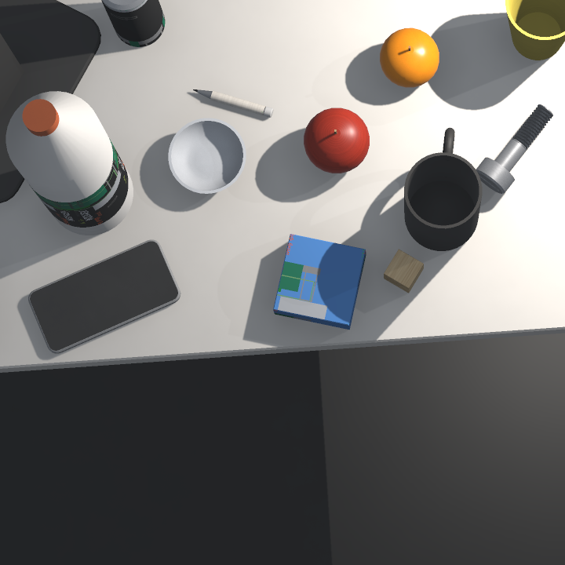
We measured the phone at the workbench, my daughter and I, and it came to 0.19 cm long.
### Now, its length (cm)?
About 14 cm, going by the photo. Is 0.19 cm a typo?

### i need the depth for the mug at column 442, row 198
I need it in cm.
217 cm

